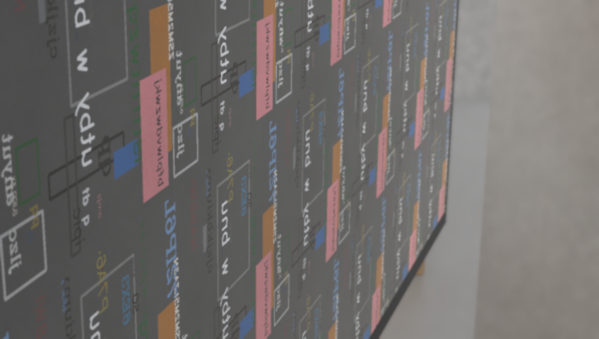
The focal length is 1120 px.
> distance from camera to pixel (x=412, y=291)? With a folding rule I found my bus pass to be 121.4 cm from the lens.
Approximately 284.8 cm
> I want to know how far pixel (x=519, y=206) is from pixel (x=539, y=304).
Approximately 10.2 cm
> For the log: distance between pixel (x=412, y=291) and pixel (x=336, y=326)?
Approximately 240.1 cm
